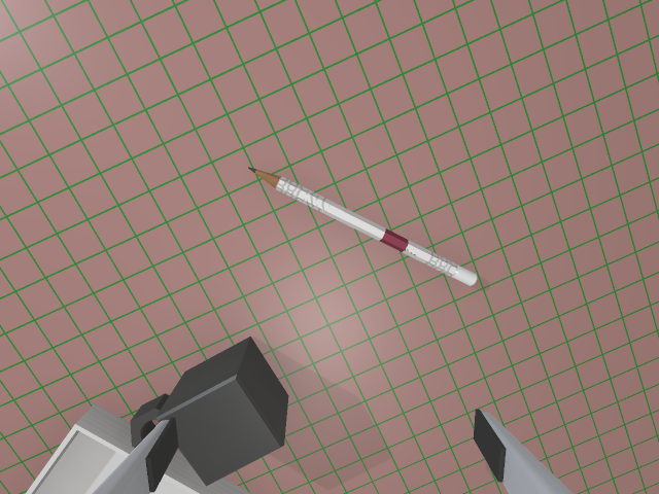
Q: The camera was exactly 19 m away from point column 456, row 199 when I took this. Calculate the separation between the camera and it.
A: About 19 centimeters, going by the photo. Is 19 m a typo?
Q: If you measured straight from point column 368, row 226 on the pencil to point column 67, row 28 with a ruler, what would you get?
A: 17 centimeters
